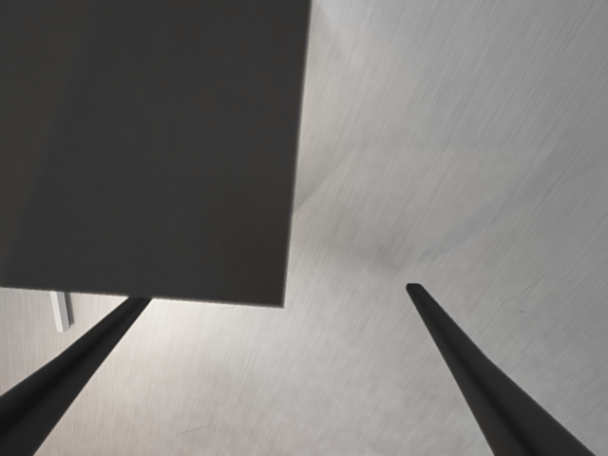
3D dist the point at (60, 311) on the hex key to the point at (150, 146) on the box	13.5 cm.
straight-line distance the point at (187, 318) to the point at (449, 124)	14.9 cm.
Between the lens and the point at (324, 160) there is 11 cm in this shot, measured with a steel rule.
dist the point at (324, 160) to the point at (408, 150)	3.3 cm.
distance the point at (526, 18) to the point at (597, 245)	10.5 cm.
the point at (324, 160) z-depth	11 cm.
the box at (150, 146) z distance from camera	4.8 cm.
